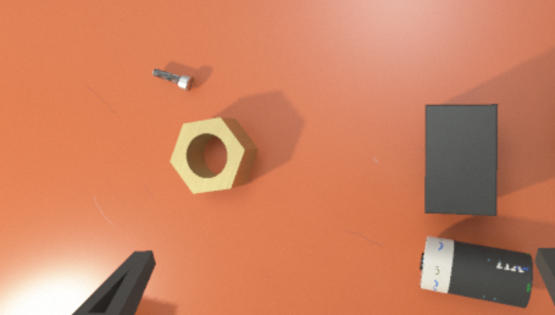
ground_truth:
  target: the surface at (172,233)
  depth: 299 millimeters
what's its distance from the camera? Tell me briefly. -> No need to estimate: it's 299 millimeters.
